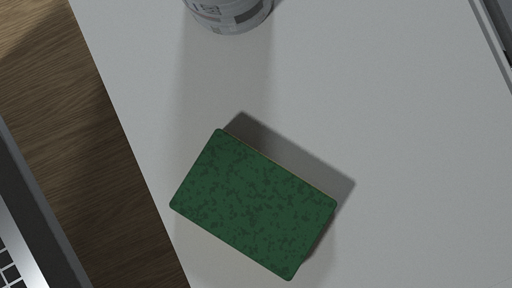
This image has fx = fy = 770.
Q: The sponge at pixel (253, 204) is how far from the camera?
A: Around 53.3 cm.
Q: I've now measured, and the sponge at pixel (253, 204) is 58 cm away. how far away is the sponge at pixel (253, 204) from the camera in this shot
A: It's 58 cm away.
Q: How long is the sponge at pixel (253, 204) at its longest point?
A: 10.8 cm.
